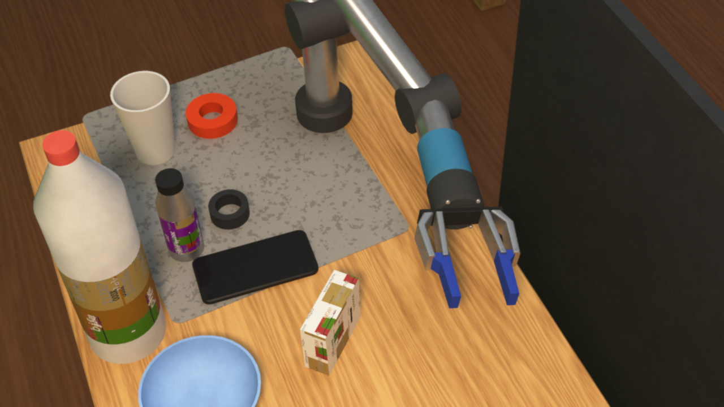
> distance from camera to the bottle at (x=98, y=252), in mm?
1014 mm.
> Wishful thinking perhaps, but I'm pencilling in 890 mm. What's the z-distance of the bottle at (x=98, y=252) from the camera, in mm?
1014 mm.
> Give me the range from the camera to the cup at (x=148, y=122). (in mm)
1285 mm.
